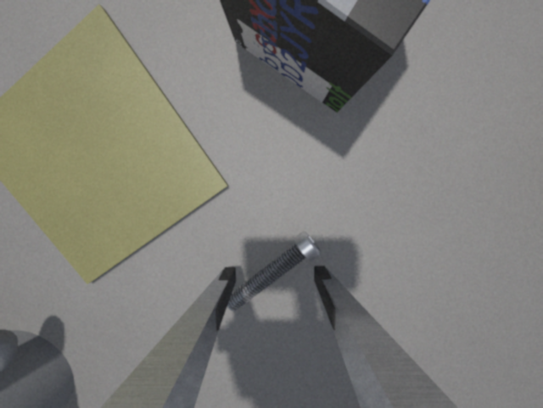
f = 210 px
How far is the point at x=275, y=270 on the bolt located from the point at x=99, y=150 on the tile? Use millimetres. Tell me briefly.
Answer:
Roughly 117 mm.
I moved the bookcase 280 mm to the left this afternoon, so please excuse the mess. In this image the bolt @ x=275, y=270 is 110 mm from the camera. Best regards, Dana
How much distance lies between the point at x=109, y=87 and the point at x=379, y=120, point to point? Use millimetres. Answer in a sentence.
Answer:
It comes to 136 mm.
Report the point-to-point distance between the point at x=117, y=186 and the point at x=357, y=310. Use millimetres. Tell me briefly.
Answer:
Straight line: 128 mm.
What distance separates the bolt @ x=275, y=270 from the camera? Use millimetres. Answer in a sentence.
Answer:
It's 110 mm, as stated.
